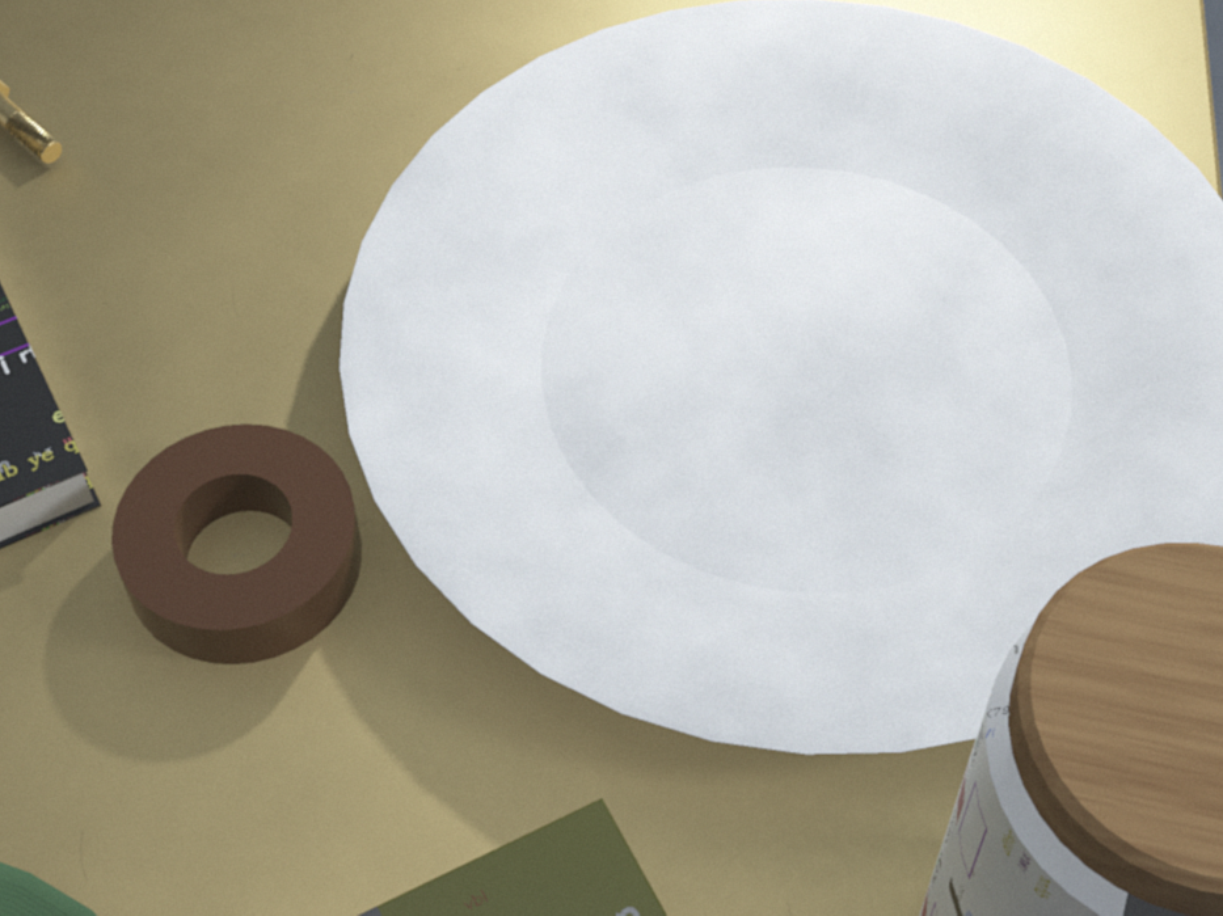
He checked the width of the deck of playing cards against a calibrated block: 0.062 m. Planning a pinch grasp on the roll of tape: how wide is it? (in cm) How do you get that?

Depth ≈ 53.8 cm
Opposite edges: (118, 571), (356, 517)
Size in pixels = √((356 - 118)² + (571 - 517)²) = 244 px
Focal length ≈ 2000 px
Actual size = depth · size in pixels / focal length = 53.8 · 244 / 2000 = 6.6 cm
